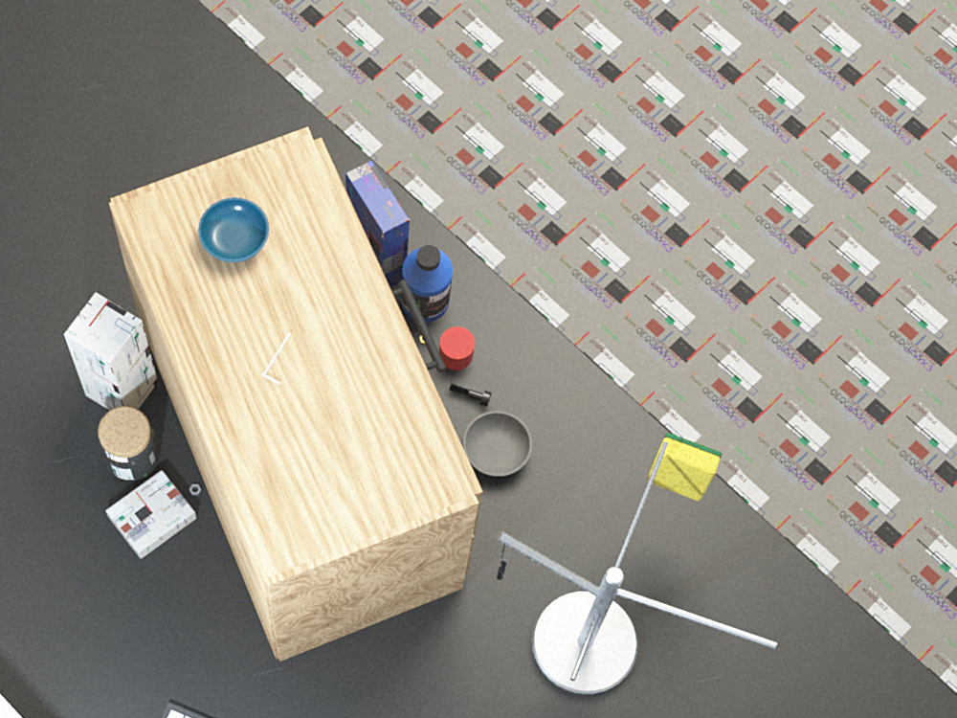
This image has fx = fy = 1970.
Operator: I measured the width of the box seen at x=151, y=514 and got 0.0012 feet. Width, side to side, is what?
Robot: It looks closer to 0.3 feet, so I'd double-check that 0.0012 feet.
